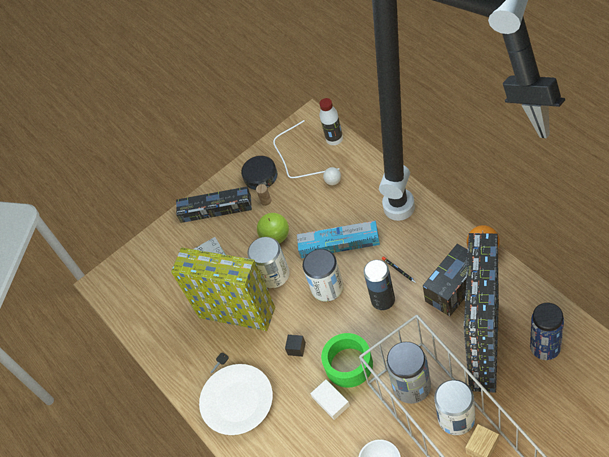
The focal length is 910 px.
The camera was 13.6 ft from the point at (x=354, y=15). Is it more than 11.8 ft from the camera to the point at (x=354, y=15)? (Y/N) Y.
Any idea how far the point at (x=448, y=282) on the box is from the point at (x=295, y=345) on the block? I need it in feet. 1.4 ft.
